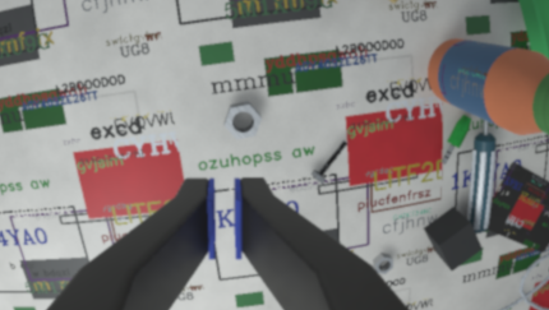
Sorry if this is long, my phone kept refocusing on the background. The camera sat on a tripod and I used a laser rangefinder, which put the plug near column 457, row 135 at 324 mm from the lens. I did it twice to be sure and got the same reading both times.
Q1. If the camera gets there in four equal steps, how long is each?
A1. 81 mm

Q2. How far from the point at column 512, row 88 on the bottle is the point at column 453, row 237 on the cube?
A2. 144 mm

